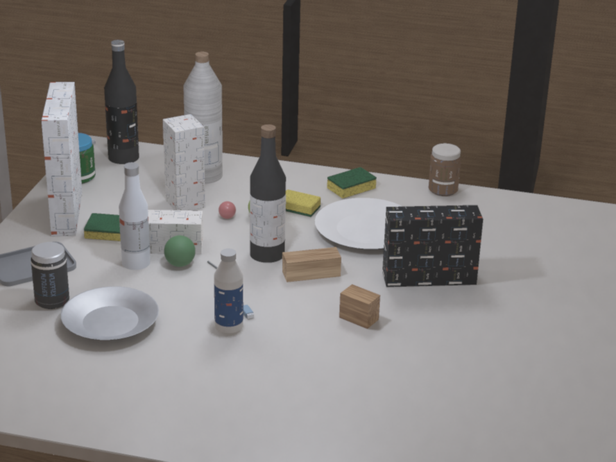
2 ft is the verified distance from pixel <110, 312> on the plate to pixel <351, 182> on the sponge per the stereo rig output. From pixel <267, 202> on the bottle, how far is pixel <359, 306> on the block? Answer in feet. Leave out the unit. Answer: 0.9
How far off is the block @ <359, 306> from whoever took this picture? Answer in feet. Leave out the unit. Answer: 7.1
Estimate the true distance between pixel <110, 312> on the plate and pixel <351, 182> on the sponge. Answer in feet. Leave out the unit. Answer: 2
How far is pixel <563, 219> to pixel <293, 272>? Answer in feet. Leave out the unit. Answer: 1.9
